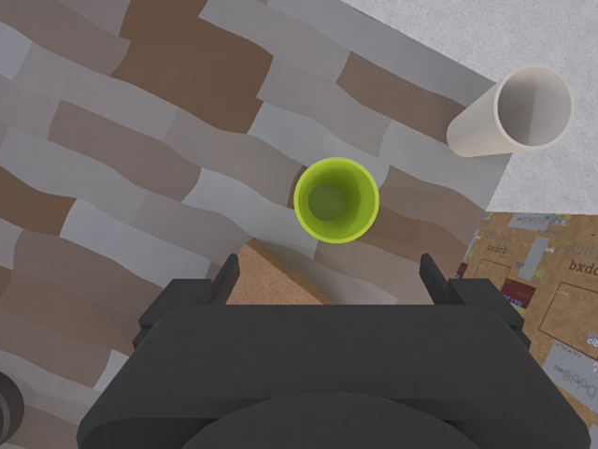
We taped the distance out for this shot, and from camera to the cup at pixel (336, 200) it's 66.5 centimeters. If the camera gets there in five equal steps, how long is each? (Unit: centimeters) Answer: 13.3
